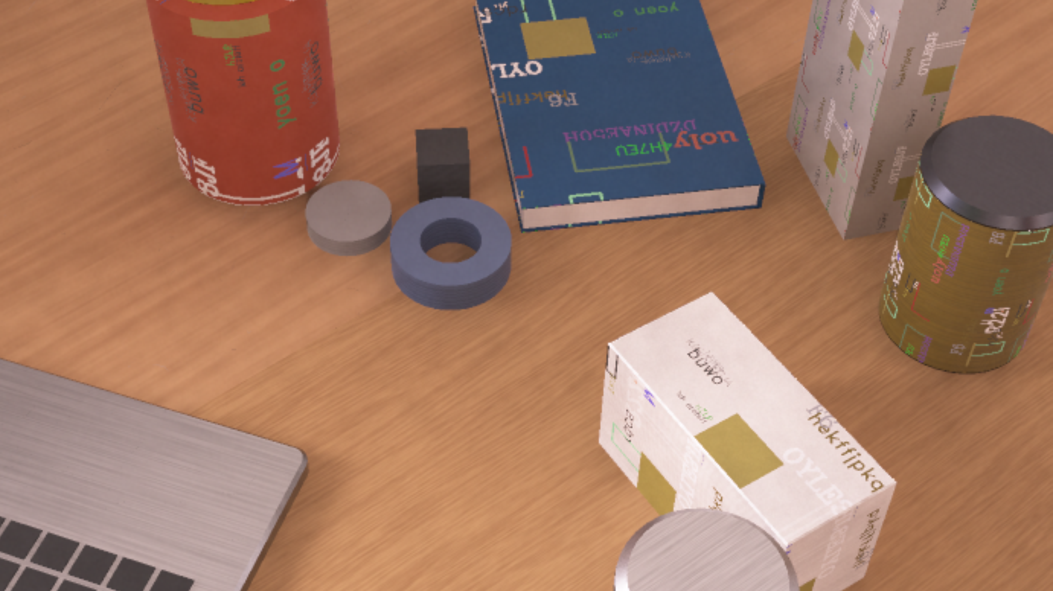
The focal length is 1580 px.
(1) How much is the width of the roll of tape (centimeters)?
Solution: ~6.2cm
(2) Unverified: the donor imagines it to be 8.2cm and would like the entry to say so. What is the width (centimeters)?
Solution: ~6.2cm
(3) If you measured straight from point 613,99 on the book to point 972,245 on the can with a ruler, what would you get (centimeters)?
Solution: ~24.4cm
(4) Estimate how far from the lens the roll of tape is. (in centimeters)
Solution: ~79.9cm
